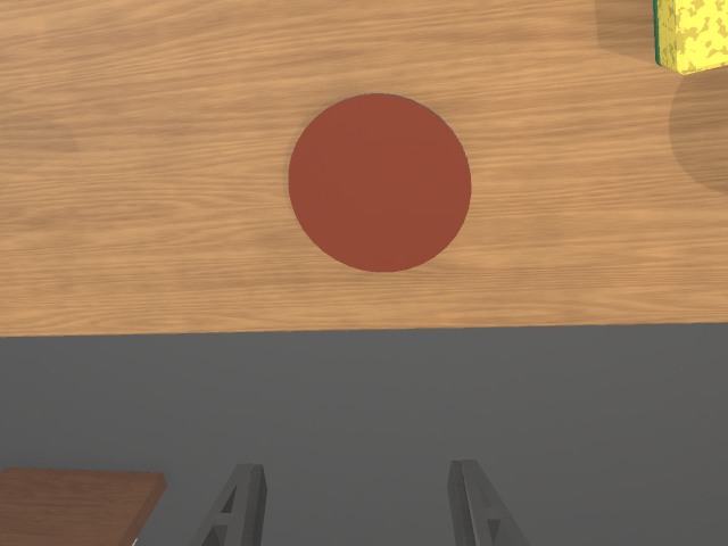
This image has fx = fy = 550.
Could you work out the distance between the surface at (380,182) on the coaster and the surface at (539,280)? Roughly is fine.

11 centimetres

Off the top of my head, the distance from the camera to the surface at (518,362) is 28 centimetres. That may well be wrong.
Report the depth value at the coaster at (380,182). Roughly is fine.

30 centimetres

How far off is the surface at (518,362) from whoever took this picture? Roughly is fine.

127 centimetres

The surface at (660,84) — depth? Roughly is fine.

26 centimetres

